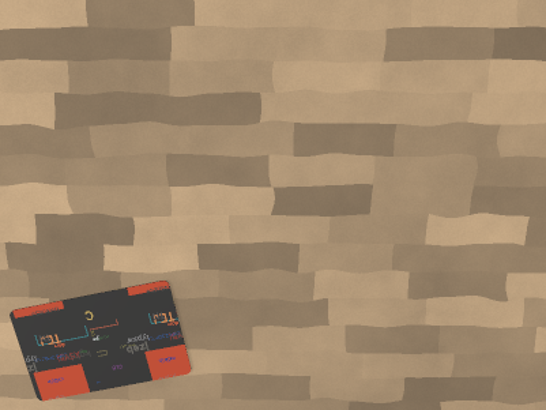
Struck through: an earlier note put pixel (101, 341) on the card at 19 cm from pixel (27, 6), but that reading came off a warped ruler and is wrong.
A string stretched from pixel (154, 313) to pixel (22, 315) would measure 6.9 cm.
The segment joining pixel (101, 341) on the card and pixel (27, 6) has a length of 16.8 cm.
